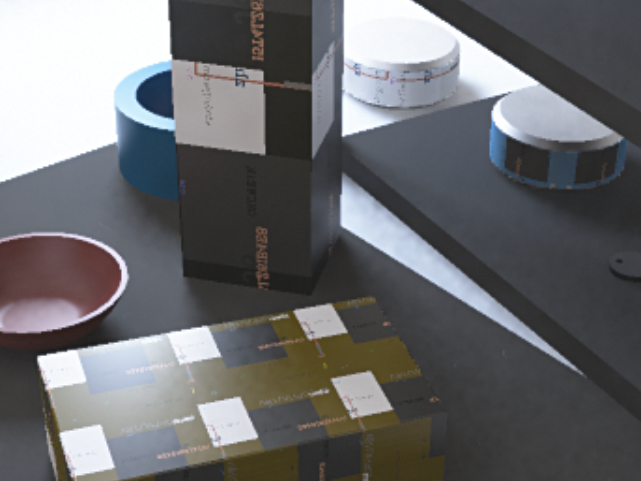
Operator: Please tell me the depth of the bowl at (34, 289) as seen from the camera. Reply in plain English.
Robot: Roughly 31.9 inches from the viewpoint.
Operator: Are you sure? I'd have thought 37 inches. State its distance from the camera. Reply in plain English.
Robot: 31.9 inches from the camera.
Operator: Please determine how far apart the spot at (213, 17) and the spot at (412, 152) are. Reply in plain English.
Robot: It's about 8.6 inches.
